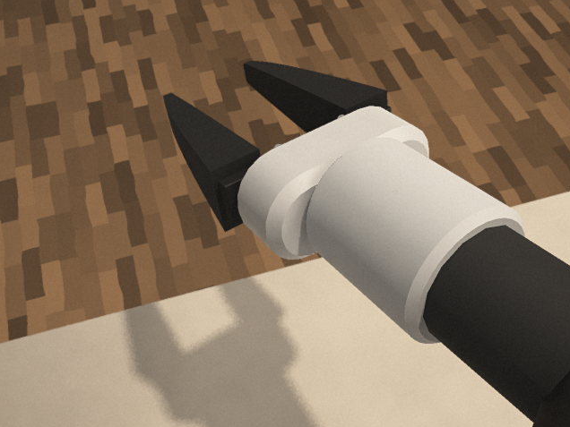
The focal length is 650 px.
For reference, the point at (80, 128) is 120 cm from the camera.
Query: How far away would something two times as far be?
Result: 240 cm
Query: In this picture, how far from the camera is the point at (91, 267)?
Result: About 101.8 cm
